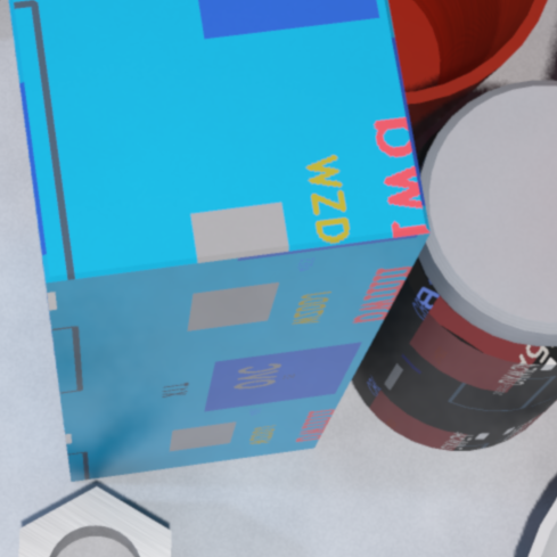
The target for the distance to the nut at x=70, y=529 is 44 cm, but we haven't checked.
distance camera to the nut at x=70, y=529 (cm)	51.1
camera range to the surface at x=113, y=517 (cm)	51.3
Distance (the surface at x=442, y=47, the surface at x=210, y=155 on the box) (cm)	23.6
